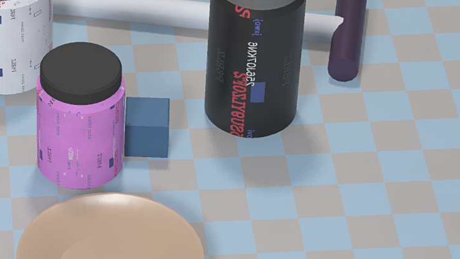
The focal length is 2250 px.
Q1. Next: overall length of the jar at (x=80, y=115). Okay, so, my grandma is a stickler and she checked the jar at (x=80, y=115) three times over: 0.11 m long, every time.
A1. 0.11 m.

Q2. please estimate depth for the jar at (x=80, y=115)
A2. 1.64 m.

